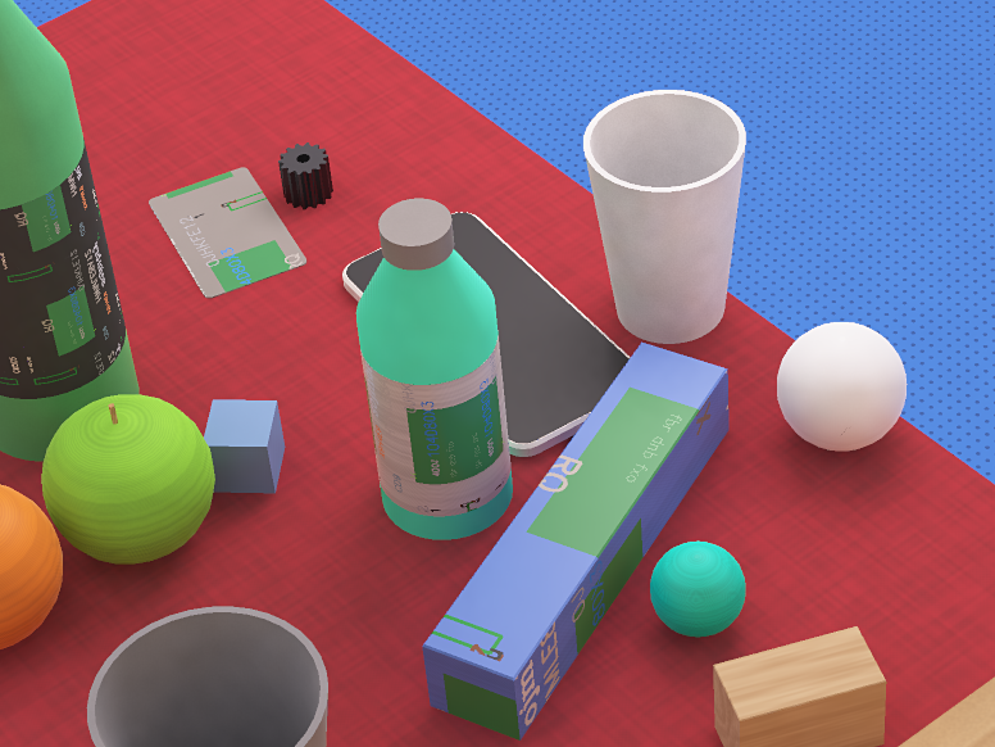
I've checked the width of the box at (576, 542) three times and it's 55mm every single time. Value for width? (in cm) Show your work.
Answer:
True size = 5.5 cm (your figure)
There's nothing to calculate: the width is 5.5 cm.
